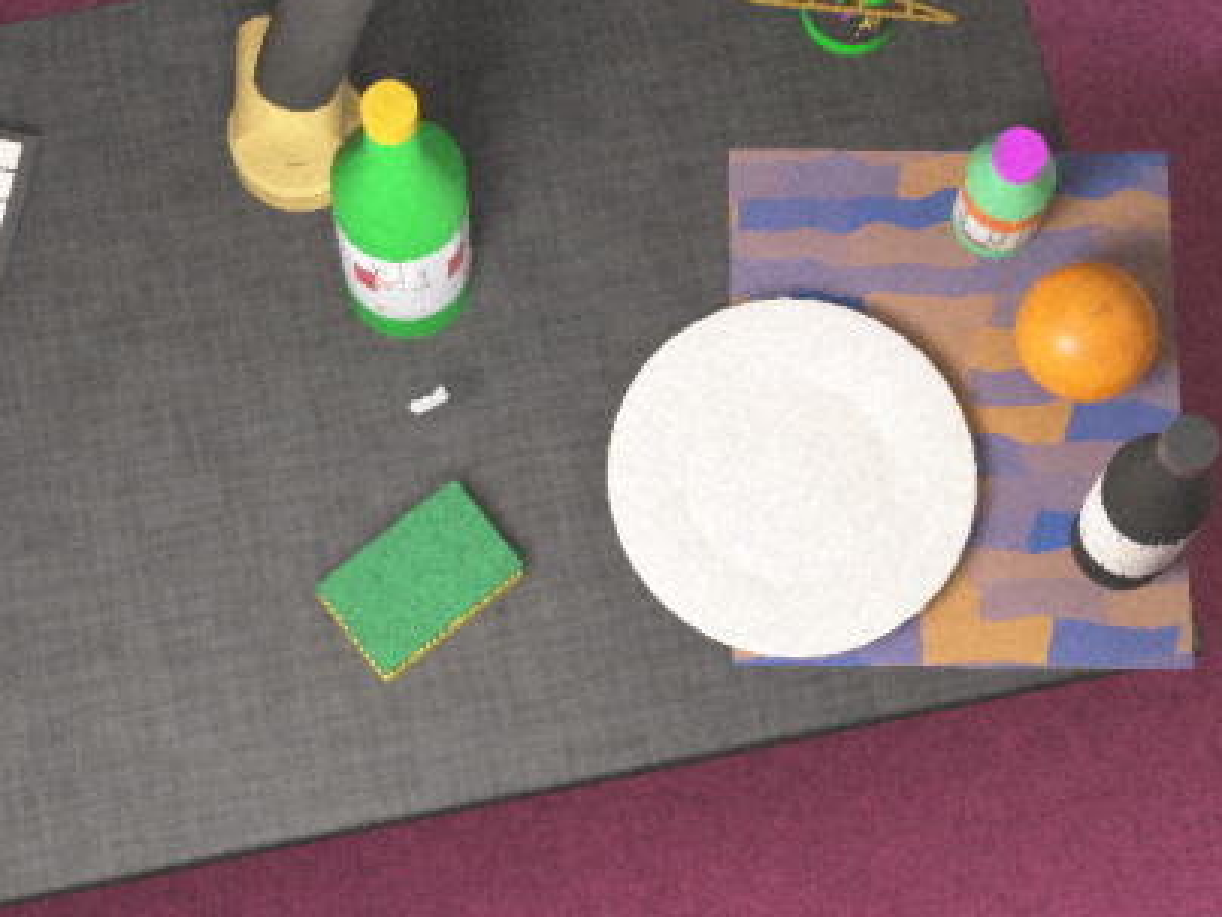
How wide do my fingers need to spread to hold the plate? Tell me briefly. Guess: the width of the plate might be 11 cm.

About 22 cm across.

